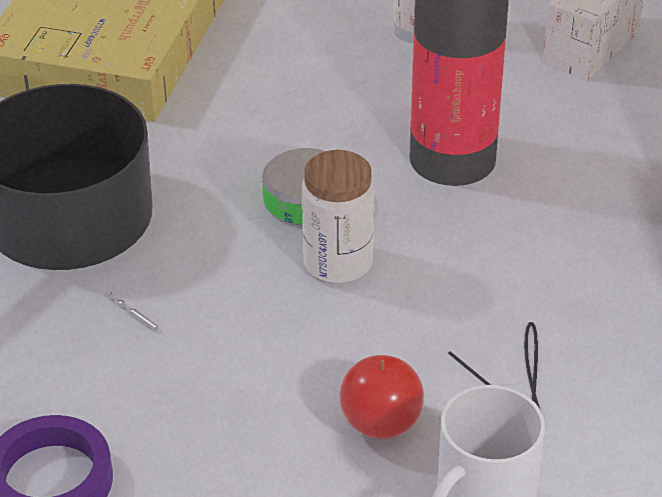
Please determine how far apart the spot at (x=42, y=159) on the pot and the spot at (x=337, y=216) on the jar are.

Straight line: 1.2 feet.

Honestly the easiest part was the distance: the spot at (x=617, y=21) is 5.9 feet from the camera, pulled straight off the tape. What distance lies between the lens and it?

5.9 feet from the camera.

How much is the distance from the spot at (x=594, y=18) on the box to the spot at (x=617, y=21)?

Straight line: 0.2 feet.

